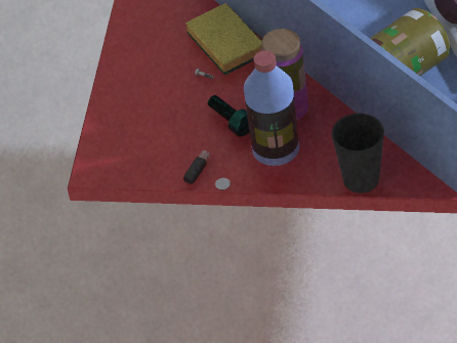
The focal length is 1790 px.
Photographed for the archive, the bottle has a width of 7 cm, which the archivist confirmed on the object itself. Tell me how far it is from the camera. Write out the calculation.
True size = 7.0 cm (given)
Endpoints: (247, 110), (294, 105)
Size in pixels = sqrt((294 - 247)^2 + (110 - 105)^2) = 47 px
Depth = focal length * true size / size in pixels = 1790 * 7.0 / 47 = 266.6 cm
